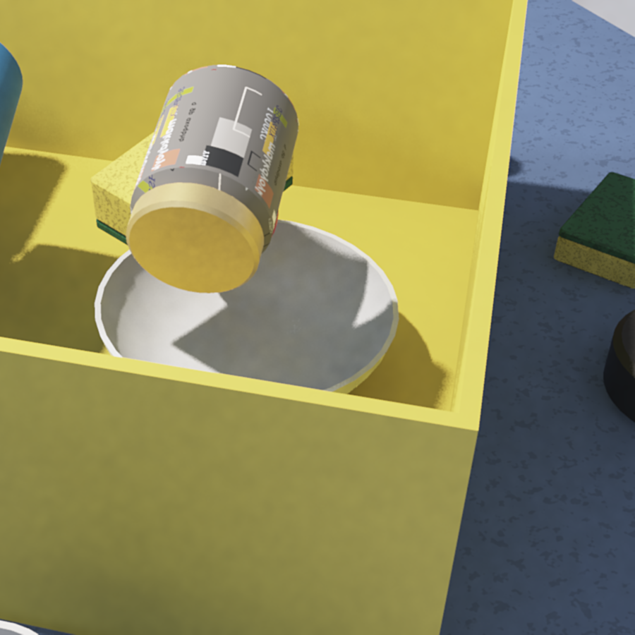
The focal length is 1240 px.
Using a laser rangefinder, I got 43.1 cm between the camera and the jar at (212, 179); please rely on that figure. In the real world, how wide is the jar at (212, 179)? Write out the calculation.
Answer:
Distance ≈ 43.1 cm (your figure)
Endpoints: (146, 156), (280, 201)
Size in pixels = √((280 - 146)² + (201 - 156)²) = 141 px
Real size = distance · size in pixels / focal length = 43.1 · 141 / 1240 = 4.9 cm
